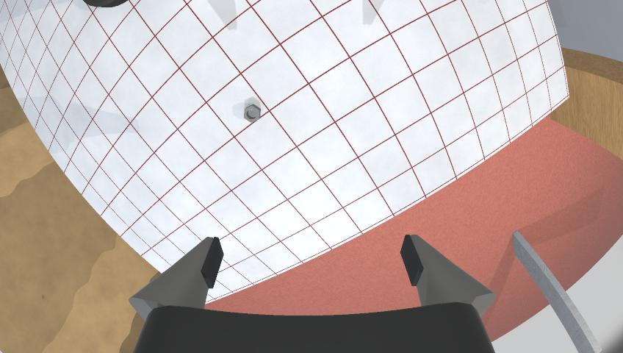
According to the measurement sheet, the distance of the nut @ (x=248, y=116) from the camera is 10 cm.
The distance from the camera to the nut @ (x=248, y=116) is 10 cm.
